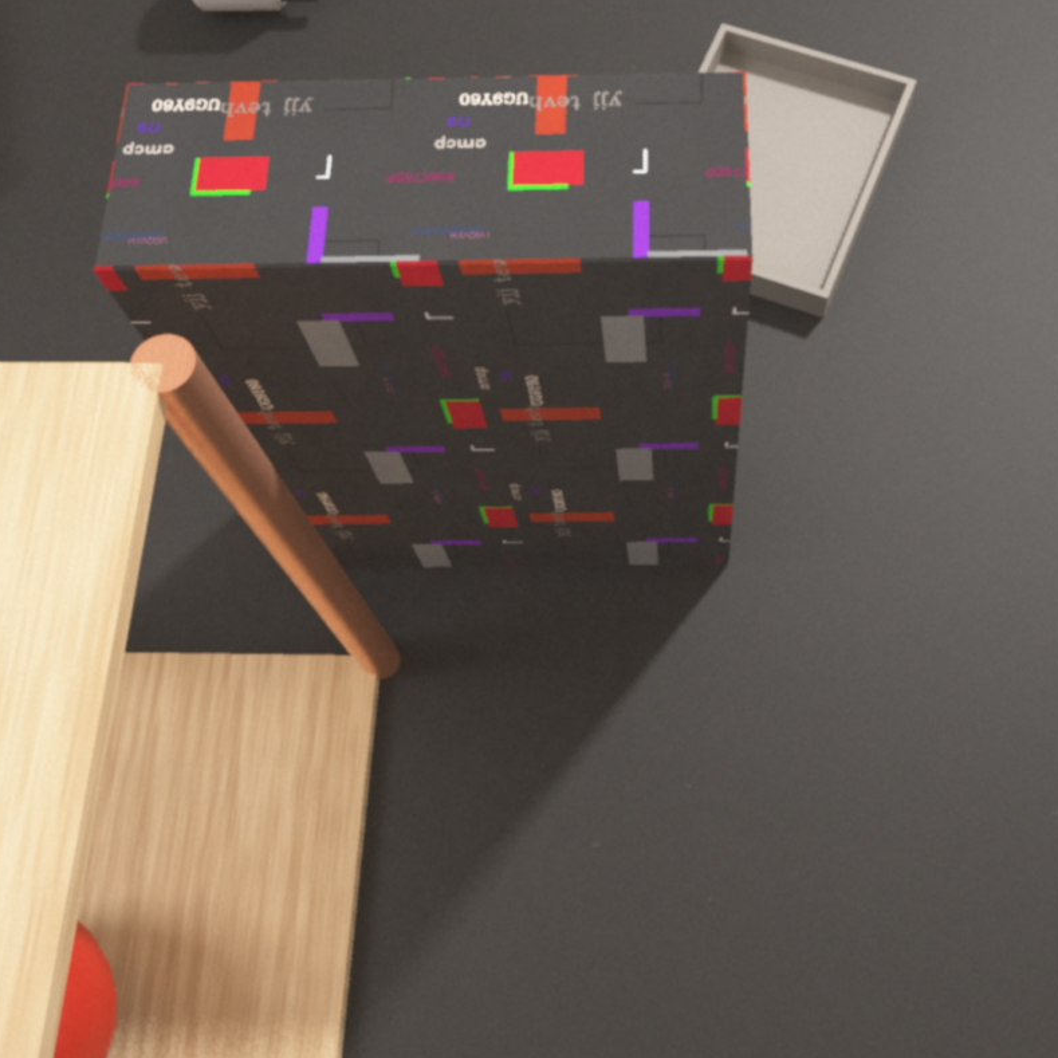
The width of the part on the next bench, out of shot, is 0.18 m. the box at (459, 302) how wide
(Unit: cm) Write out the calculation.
Depth: about 36.4 cm
Opposite edges: (133, 324), (748, 317)
Span in pixels = sqrt((748 - 133)^2 + (324 - 317)^2) = 615 px
Focal length: about 1350 px
Actual span = depth * span in pixels / focal length = 36.4 * 615 / 1350 = 16.6 cm
